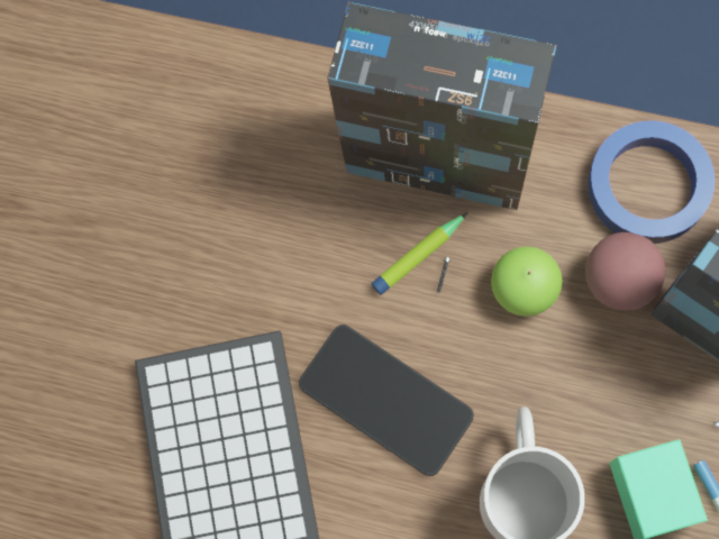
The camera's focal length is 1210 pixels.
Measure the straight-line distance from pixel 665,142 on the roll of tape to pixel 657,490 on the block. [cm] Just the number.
30.9

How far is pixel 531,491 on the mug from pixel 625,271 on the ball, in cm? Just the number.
20.1

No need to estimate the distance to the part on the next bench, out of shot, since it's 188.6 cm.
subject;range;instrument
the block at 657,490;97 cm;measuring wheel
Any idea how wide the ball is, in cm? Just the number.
6.4

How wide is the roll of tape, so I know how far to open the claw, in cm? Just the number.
10.6

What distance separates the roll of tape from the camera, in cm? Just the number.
107.3

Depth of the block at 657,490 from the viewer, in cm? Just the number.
97

